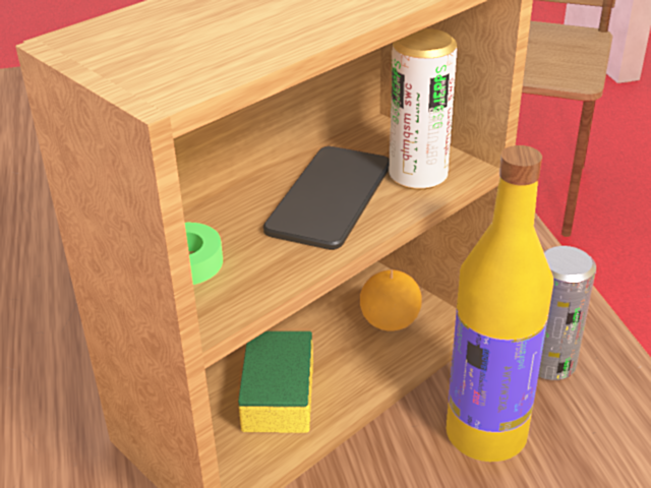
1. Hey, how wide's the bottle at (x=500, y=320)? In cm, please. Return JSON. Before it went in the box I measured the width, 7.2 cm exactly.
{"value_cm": 7.2}
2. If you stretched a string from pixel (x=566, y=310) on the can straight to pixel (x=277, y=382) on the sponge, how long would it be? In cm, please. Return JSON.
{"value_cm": 27.6}
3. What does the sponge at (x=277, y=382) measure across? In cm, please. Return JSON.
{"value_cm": 6.4}
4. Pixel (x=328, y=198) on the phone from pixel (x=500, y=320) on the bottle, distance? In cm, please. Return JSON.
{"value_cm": 18.2}
